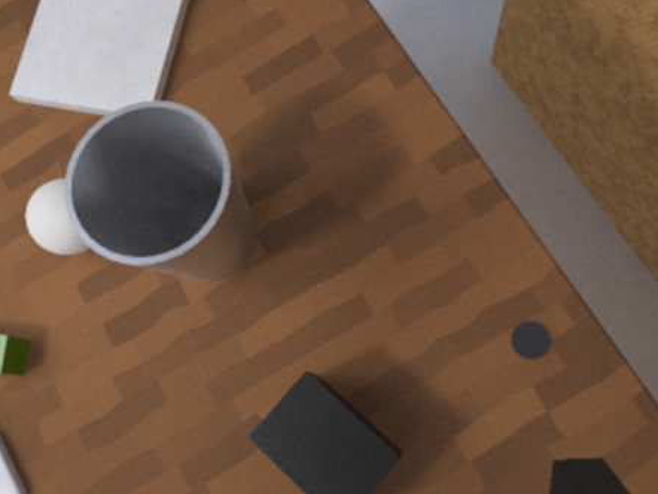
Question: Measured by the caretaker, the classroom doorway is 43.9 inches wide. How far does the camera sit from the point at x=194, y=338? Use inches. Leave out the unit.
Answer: 15.5

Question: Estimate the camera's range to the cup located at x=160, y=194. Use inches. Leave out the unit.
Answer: 14.9

